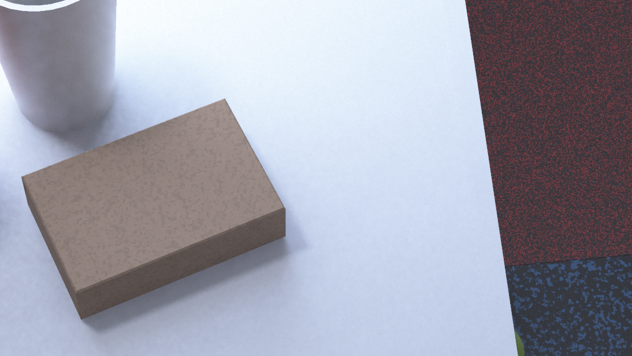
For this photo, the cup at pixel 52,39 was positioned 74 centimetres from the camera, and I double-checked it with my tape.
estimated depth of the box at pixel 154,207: 76 centimetres.
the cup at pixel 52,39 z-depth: 74 centimetres.
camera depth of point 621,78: 246 centimetres.
